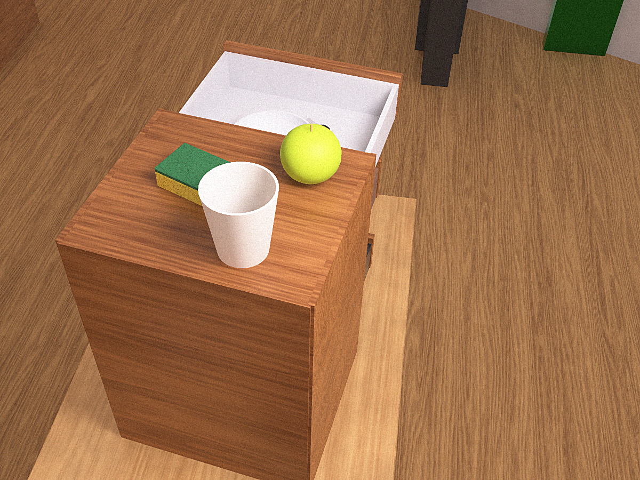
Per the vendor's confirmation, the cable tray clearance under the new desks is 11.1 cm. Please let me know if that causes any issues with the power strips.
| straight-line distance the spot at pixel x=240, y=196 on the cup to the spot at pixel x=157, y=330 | 22 cm |
